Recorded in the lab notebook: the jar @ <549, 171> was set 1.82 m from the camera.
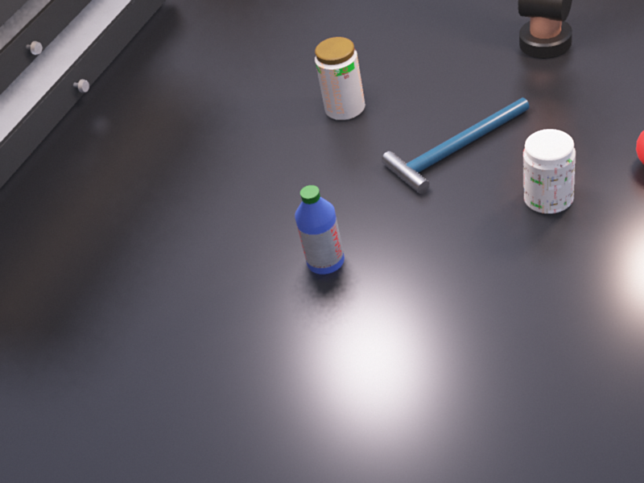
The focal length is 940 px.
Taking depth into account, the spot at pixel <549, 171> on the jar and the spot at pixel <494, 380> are 0.44 m apart.
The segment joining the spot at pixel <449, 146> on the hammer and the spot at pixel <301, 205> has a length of 0.43 m.
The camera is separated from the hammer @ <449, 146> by 2.06 m.
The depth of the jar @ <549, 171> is 1.82 m.
